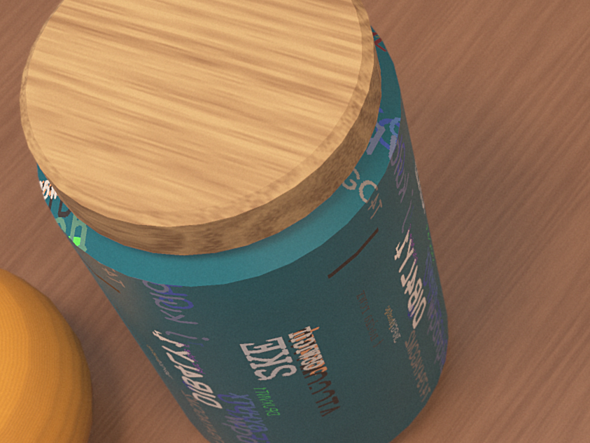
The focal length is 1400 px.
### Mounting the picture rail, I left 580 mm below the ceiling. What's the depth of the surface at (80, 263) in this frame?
411 mm

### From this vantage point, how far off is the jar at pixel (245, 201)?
255 mm

